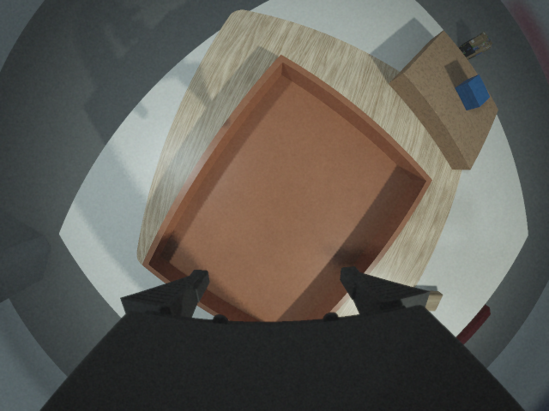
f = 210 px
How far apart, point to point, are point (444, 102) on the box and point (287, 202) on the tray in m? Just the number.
0.246

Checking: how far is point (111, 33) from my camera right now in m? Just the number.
0.865

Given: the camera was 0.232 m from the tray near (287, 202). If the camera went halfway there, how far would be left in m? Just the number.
0.116

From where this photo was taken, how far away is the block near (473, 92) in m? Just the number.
0.153

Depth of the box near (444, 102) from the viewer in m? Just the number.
0.18

